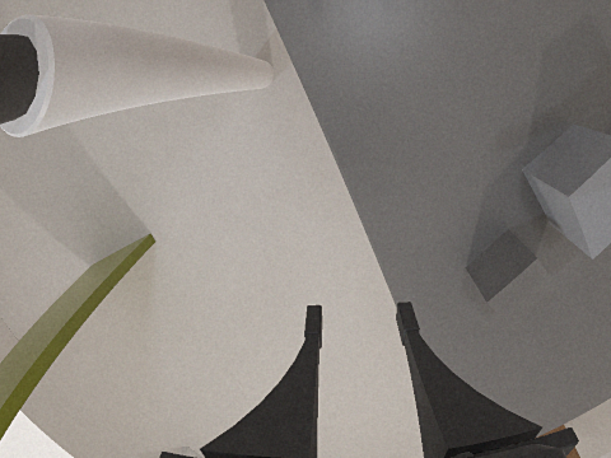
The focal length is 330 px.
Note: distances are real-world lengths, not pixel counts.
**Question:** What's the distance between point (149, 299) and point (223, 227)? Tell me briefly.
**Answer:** Somewhere around 53.4 centimetres.

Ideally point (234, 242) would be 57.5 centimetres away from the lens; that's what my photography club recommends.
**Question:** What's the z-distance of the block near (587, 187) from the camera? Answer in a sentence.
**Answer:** The camera is 12.8 centimetres from the block near (587, 187).

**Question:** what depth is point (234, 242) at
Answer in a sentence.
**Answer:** The camera is 116.6 centimetres from point (234, 242).

